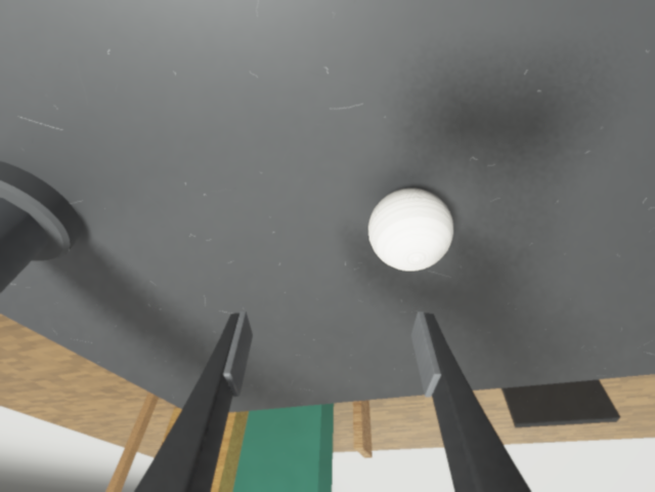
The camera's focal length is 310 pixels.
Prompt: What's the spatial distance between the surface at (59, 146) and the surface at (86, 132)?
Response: Approximately 0.026 metres.

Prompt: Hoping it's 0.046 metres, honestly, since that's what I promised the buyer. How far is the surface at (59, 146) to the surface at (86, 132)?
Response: That's roughly 0.026 metres.

